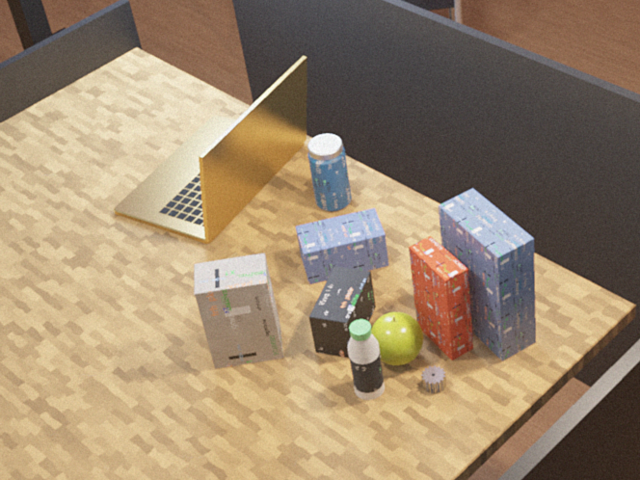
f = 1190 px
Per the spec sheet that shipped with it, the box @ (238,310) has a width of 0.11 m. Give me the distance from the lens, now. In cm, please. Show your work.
Real size ≈ 11.0 cm (from the question)
Opposite edges: (202, 319), (275, 303)
Apparent size = √((275 − 202)² + (319 − 303)²) = 75 px
Depth = focal length × real size ÷ apparent size = 1190 × 11.0 ÷ 75 = 174.5 cm
